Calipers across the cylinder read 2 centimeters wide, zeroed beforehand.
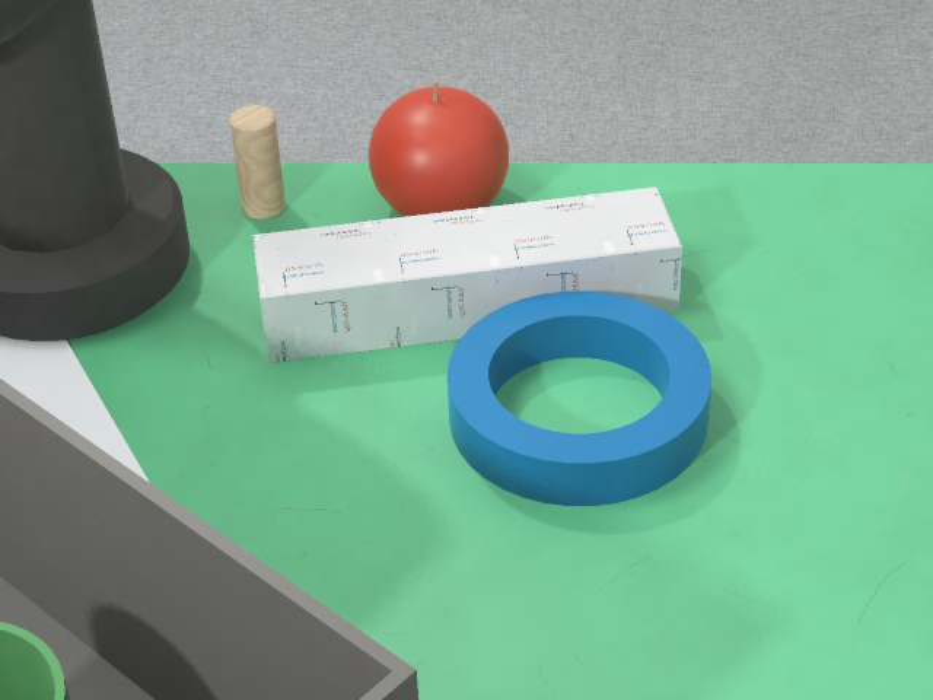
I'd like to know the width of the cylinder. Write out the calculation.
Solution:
Real size = 2.0 cm, as given
So the width is 2.0 cm.
